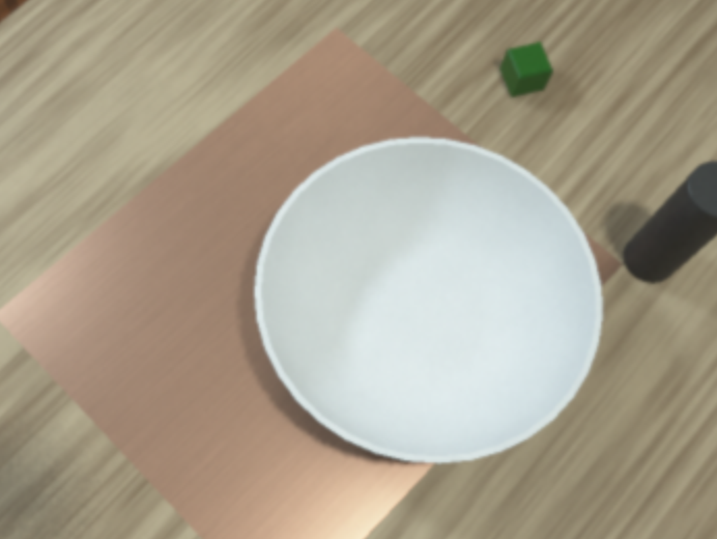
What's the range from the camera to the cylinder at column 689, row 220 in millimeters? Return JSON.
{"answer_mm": 410}
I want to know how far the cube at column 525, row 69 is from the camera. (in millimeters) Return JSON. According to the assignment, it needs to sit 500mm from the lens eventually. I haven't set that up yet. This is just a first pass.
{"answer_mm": 499}
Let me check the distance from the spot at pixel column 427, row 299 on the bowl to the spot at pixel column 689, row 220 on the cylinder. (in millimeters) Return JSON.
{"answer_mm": 136}
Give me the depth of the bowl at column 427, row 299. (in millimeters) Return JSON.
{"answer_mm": 458}
